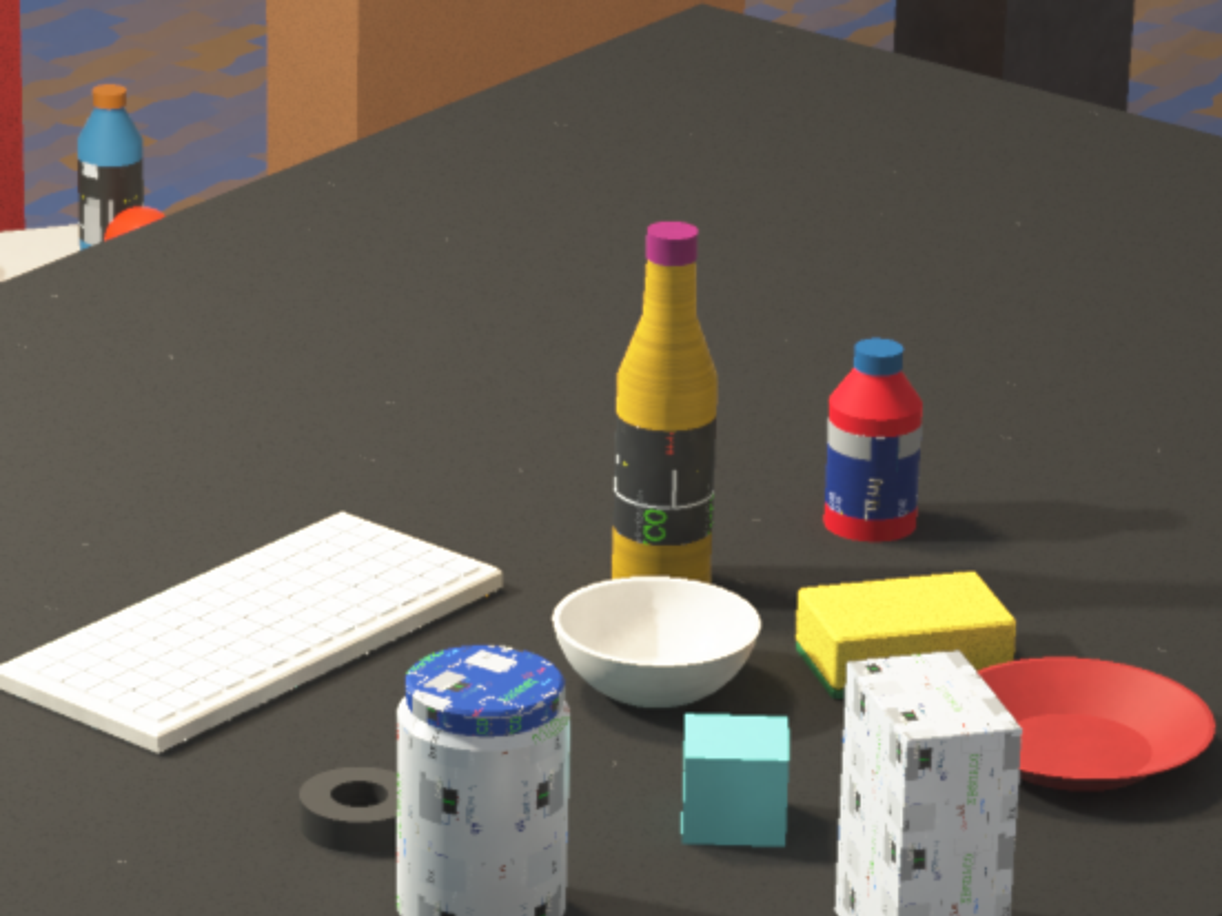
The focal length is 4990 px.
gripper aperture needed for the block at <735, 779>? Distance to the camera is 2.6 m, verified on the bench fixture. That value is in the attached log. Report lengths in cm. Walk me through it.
Depth = 260.0 cm (given)
Opposite edges: (683, 778), (785, 782)
Apparent span = sqrt((785 - 683)**2 + (782 - 778)**2) = 102 px
True span = depth * apparent span / focal length = 260.0 * 102 / 4990 = 5.3 cm
